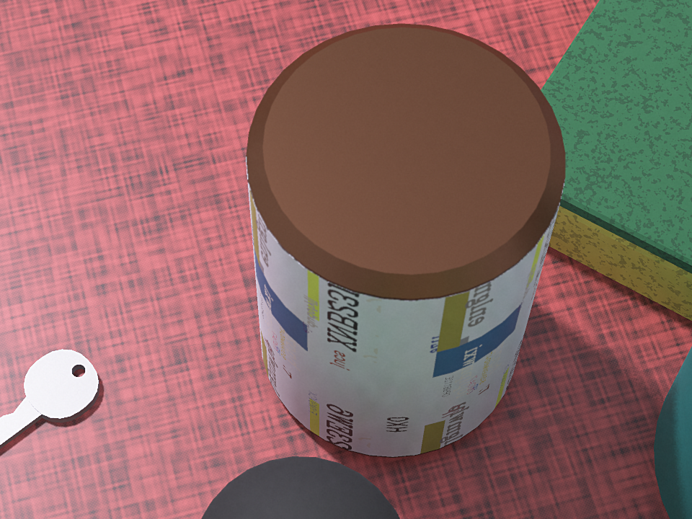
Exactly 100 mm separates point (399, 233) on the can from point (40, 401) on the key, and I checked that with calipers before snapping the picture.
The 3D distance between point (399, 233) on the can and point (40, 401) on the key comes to 100 mm.
